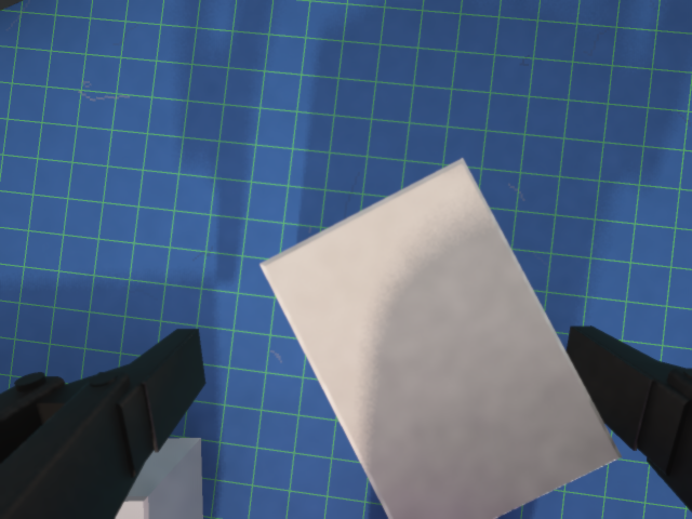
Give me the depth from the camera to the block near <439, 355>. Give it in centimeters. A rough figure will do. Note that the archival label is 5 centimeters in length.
About 7 centimeters
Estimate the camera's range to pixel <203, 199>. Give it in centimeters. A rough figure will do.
About 12 centimeters
